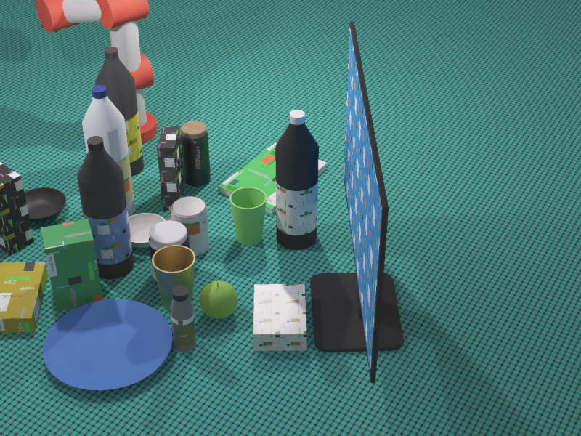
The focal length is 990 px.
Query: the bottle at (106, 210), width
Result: 0.09 m
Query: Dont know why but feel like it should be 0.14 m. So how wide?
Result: 0.09 m
